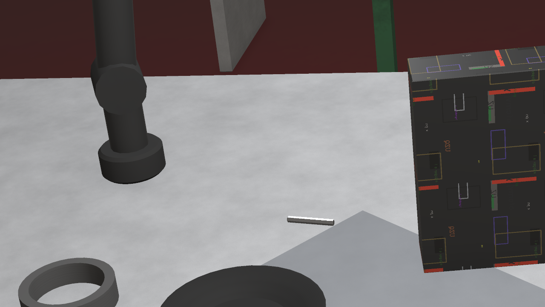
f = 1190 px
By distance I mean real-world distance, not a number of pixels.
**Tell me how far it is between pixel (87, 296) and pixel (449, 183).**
0.366m or so.

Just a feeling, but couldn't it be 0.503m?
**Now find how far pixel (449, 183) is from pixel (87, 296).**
roughly 0.366m

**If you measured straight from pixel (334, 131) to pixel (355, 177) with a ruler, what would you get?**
Roughly 0.13m.

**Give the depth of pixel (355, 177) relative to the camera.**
Maybe 1.364m.

